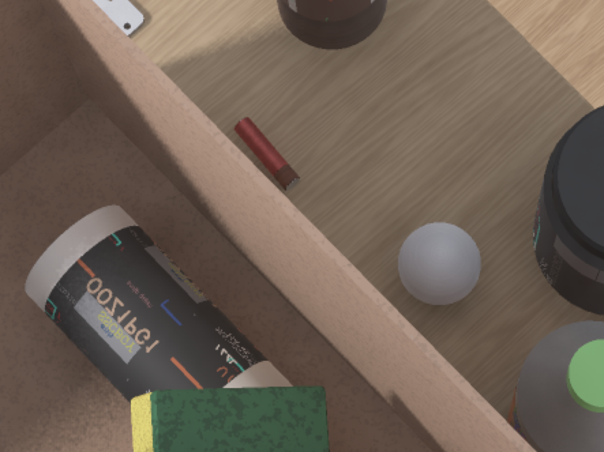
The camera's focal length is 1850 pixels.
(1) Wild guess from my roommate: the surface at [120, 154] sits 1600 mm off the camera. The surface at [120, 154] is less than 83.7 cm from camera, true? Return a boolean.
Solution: False
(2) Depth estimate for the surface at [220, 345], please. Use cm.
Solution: 90.7
